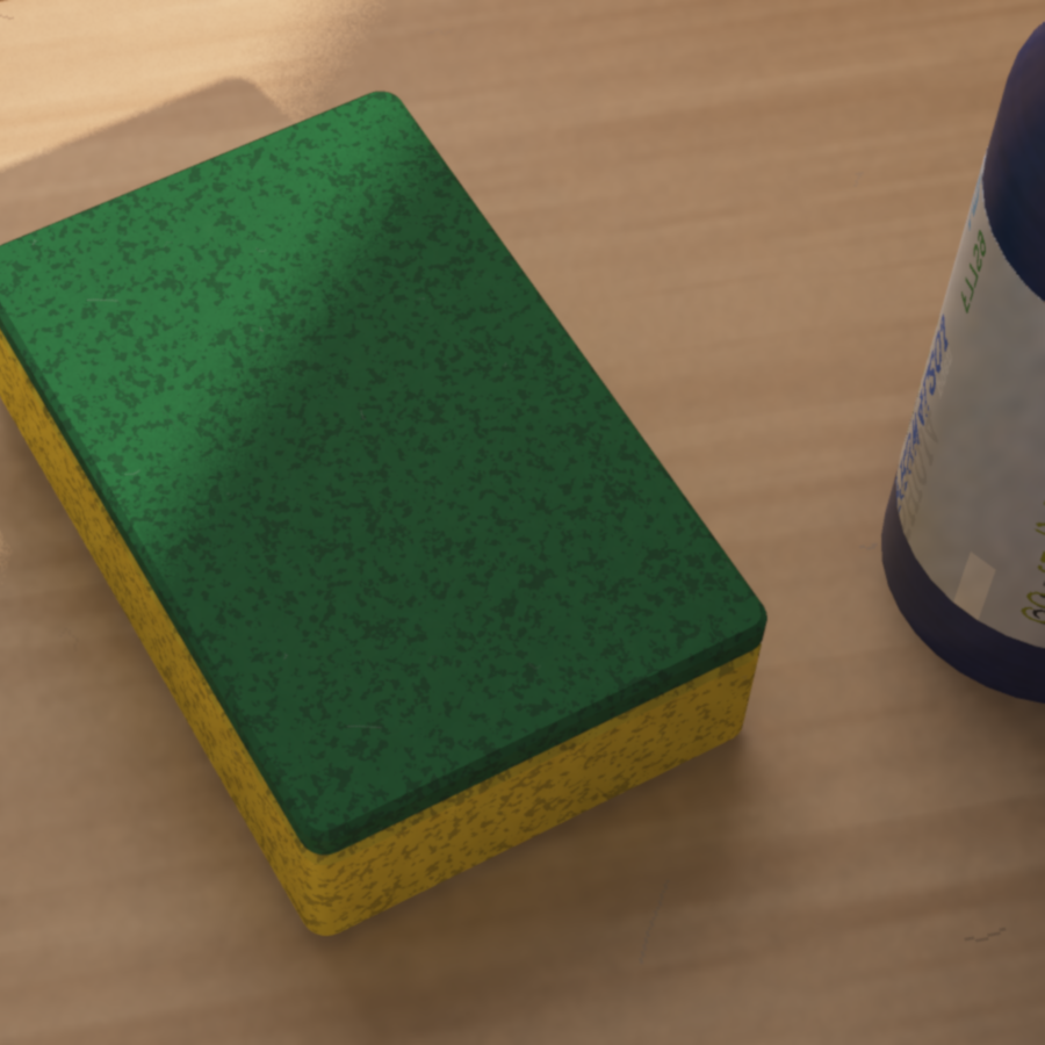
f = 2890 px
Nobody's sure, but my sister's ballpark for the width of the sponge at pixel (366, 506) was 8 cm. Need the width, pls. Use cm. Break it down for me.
Depth ≈ 41.3 cm
Edges: (133, 625), (588, 362)
Apparent size = √((588 - 133)² + (625 - 362)²) = 526 px
Actual size = depth × apparent size / focal length = 41.3 × 526 / 2890 = 7.5 cm
